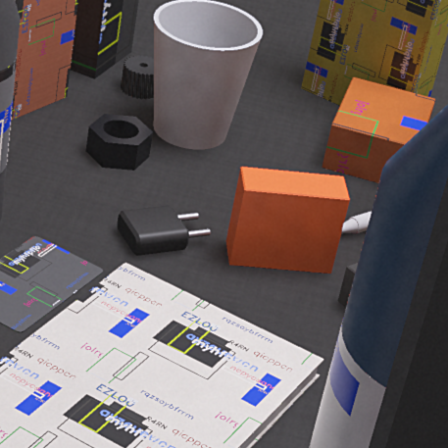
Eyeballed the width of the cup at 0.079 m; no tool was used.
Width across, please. I'd estimate 0.064 m.
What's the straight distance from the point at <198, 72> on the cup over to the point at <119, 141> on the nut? Around 0.071 m, point to point.
